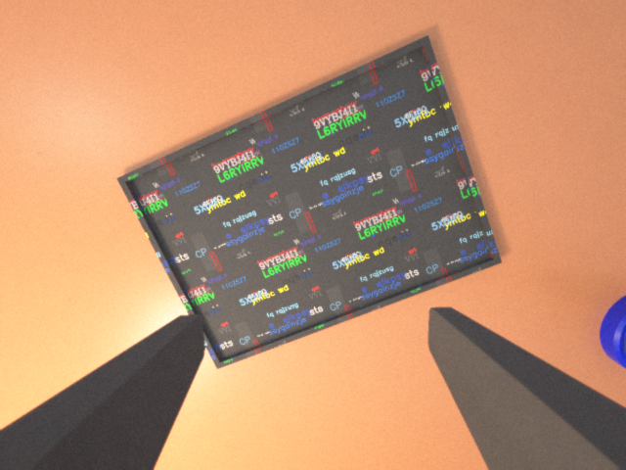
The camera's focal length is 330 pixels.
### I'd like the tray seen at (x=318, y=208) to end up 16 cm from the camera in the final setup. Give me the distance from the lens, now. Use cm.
32.6 cm

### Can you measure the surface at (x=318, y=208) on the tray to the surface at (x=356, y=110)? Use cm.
9.7 cm

